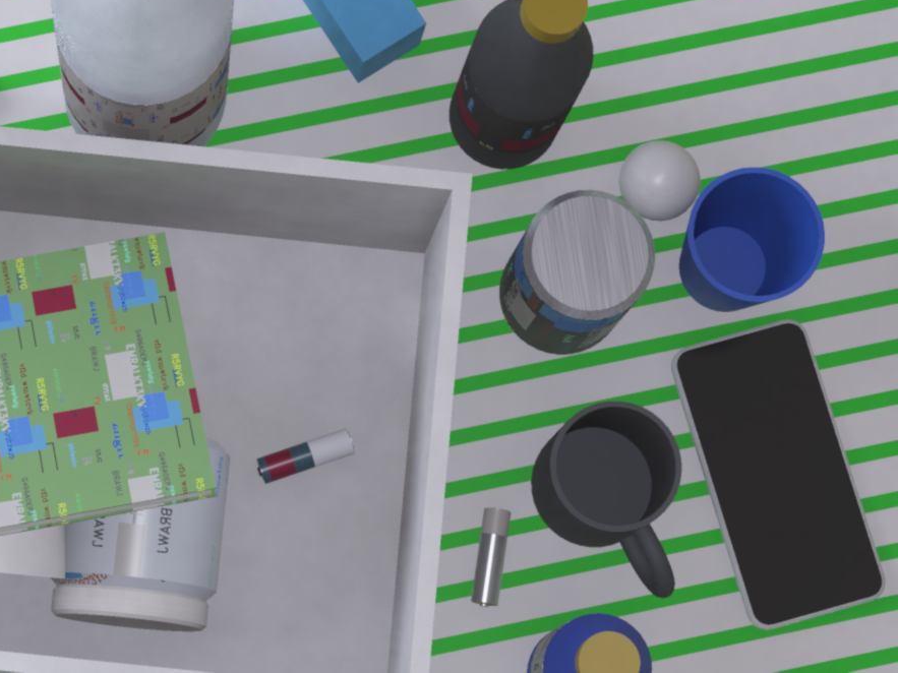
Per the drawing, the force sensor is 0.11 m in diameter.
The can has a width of 0.06 m.
